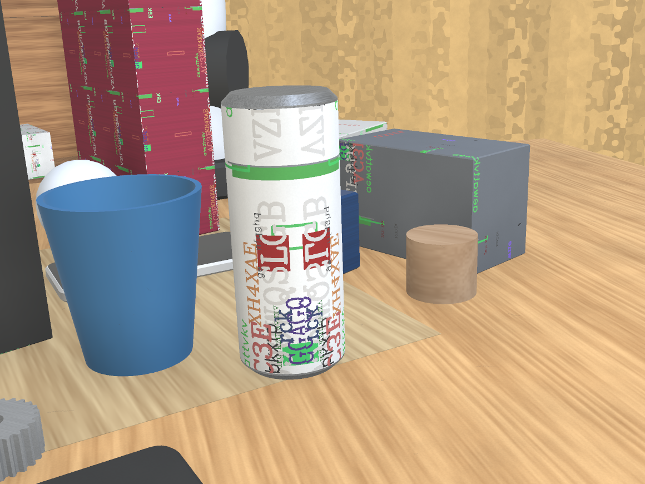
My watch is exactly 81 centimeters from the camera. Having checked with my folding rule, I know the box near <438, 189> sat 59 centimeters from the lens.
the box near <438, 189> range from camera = 59 centimeters
